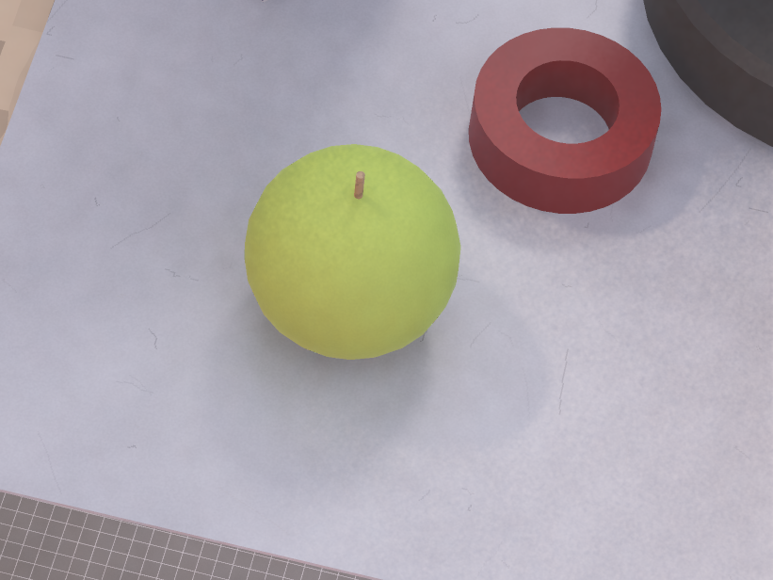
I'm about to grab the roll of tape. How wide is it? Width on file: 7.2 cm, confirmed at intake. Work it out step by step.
Physical span ≈ 7.2 cm (given)
No estimate is needed, so the answer is 7.2 cm.
